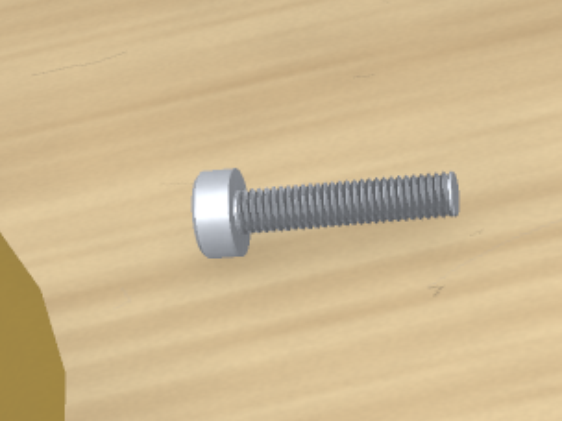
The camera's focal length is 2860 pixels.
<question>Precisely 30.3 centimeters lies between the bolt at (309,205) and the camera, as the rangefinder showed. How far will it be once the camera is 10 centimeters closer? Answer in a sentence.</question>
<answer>That comes to 20.3 centimeters.</answer>
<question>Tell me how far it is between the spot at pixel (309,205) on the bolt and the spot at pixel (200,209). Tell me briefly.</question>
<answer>1.2 centimeters</answer>
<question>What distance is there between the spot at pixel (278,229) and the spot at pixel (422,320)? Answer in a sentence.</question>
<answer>I get 2.2 centimeters.</answer>
